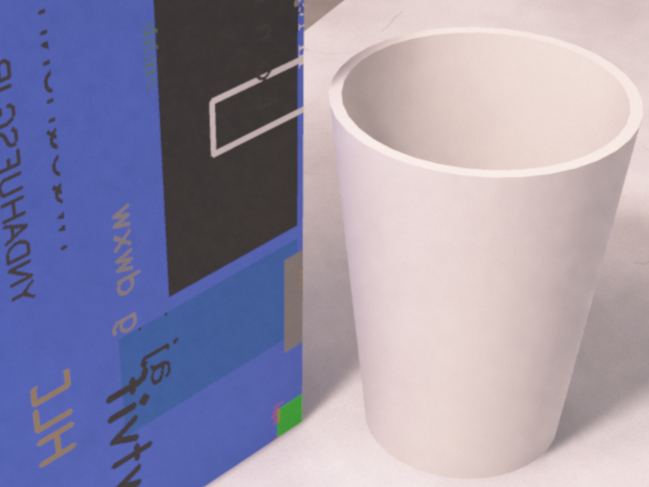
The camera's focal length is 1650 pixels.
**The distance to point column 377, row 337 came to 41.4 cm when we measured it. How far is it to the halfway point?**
Going by the figure you gave, it's 20.7 cm.

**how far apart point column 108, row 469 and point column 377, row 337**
I get 7.5 cm.

